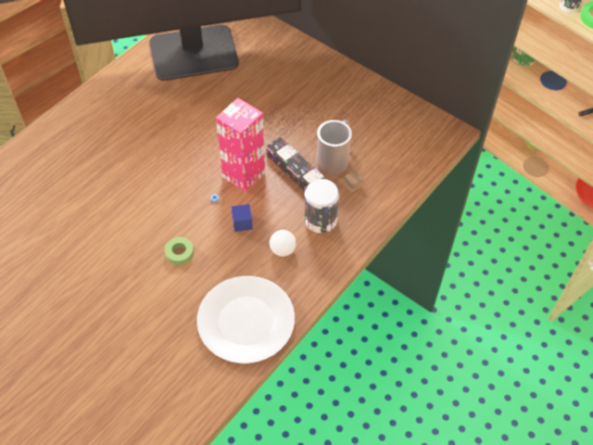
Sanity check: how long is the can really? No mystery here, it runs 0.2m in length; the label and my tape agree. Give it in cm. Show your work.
Actual size = 20.0 cm, as given
So the length is 20.0 cm.
